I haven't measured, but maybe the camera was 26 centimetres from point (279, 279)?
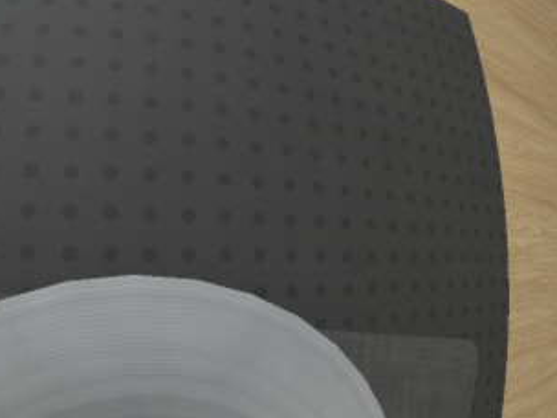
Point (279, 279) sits 19 centimetres from the camera.
